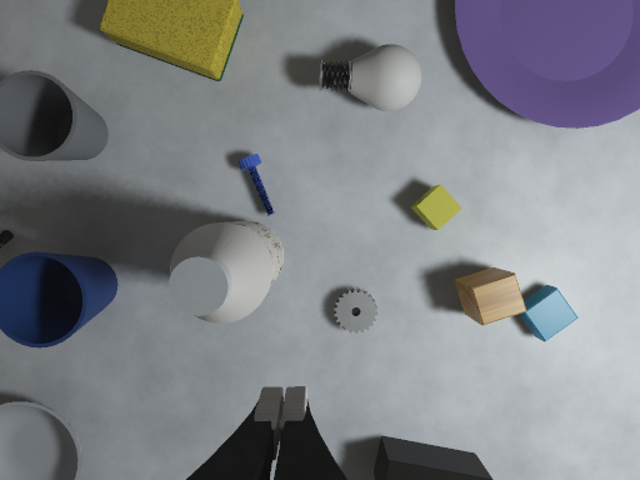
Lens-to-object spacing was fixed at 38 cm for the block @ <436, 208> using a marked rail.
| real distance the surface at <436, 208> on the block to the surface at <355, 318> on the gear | 10.7 cm |
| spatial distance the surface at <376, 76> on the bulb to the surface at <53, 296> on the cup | 29.6 cm |
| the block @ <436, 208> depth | 38 cm |
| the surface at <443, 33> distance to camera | 39.8 cm |
